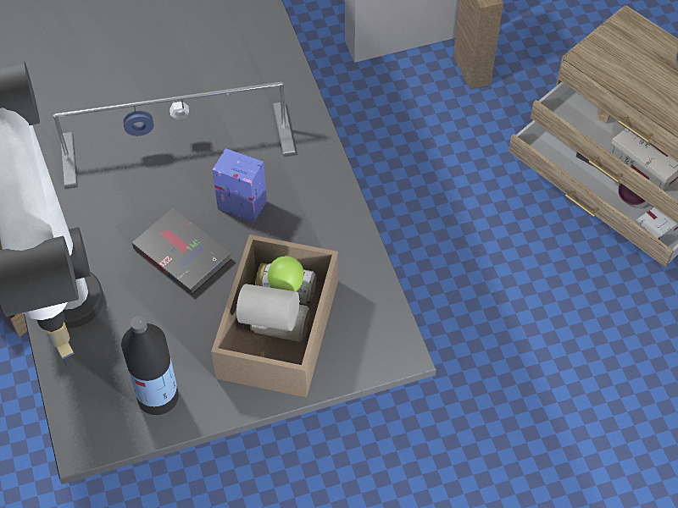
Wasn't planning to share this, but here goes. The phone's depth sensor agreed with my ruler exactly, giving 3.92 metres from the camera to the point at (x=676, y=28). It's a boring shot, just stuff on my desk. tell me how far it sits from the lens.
3.92 metres
